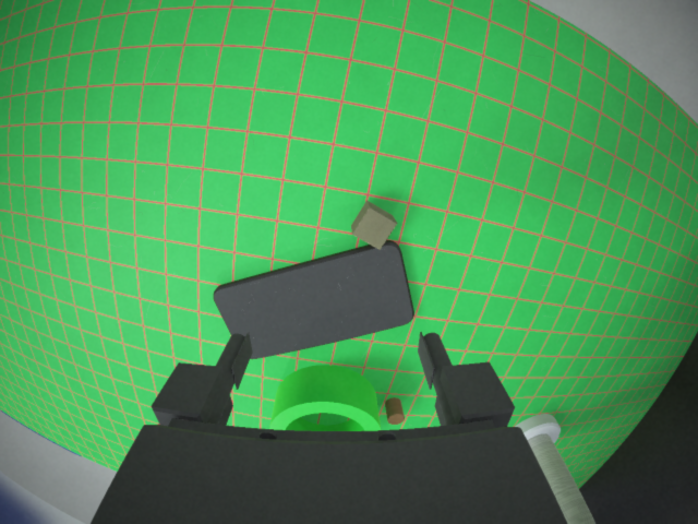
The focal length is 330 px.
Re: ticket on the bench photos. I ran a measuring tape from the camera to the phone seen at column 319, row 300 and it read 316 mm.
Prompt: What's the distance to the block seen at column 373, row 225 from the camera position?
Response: 271 mm

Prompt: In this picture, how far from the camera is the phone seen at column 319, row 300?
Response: 316 mm

